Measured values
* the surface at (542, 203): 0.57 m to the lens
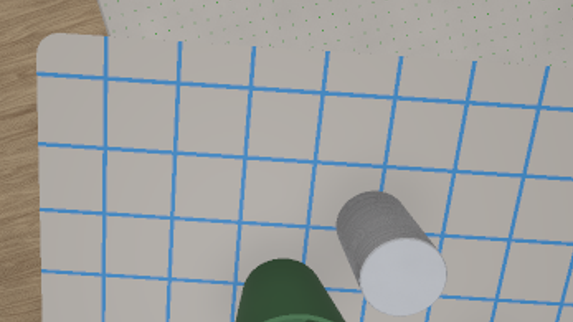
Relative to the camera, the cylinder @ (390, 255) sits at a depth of 0.454 m.
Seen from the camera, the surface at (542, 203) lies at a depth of 0.57 m.
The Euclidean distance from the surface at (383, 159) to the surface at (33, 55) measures 1.159 m.
